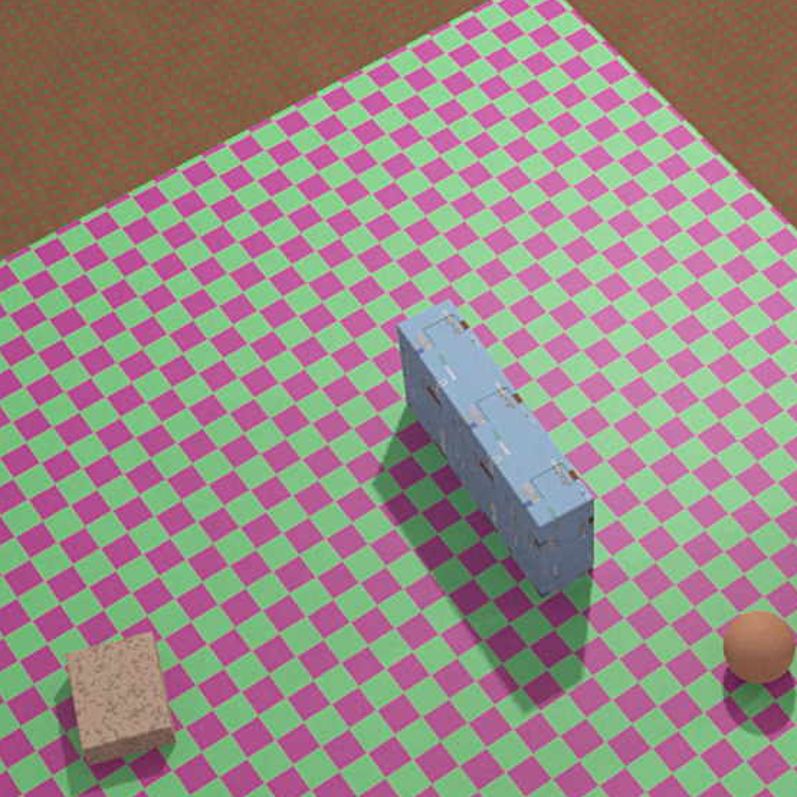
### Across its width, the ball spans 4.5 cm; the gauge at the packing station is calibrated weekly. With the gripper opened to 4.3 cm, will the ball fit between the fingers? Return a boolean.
False

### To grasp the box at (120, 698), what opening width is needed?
5.7 cm.

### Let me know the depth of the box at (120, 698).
127.9 cm.

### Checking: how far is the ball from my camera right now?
127.5 cm.

